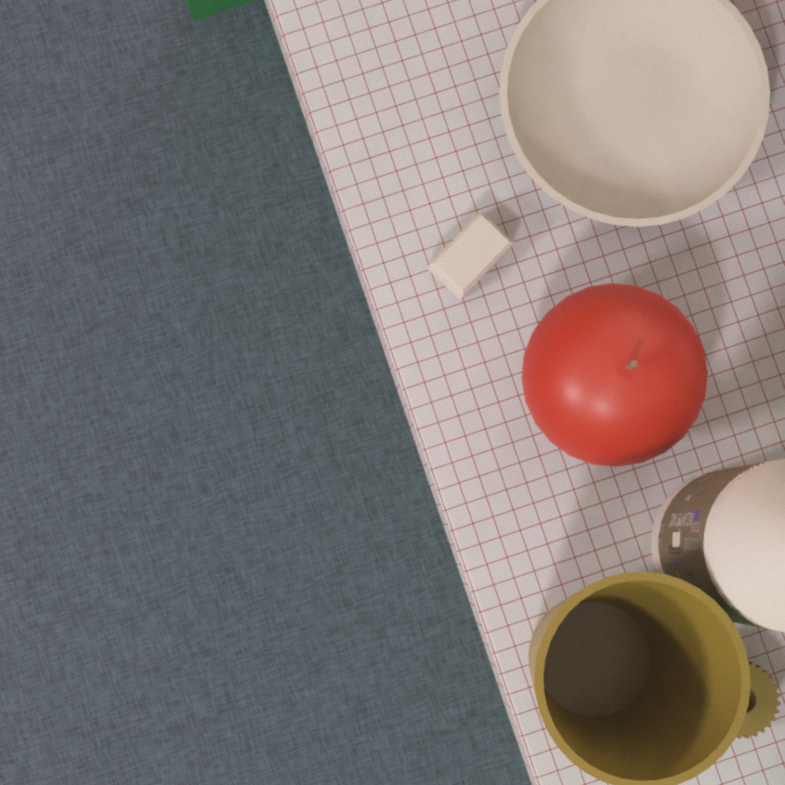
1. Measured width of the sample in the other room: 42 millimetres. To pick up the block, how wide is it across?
~19 millimetres
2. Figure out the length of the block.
~30 millimetres
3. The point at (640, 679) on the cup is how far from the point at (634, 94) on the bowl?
~233 millimetres
